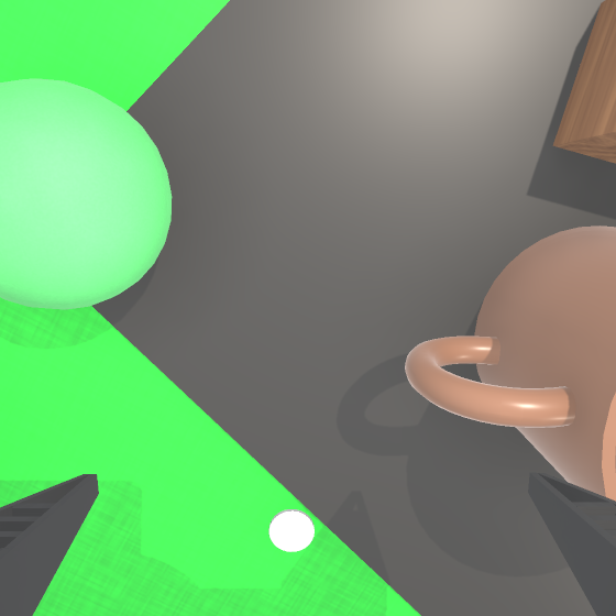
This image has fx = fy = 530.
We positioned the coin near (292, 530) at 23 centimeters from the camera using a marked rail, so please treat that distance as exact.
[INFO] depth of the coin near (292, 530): 23 centimeters.
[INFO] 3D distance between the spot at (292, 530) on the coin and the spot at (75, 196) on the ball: 17 centimeters.
